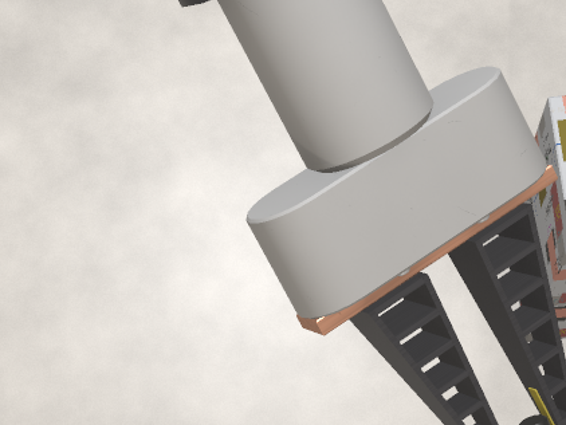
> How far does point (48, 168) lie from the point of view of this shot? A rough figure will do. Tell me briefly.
It's 108 cm away.
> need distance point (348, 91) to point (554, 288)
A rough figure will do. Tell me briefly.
About 36 cm, straight-line.
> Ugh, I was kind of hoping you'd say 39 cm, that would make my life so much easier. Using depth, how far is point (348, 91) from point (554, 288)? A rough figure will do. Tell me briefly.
I'd say 36 cm.
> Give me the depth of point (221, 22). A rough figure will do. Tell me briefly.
111 cm, roughly.
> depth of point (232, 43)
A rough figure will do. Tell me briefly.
Looks like 110 cm.
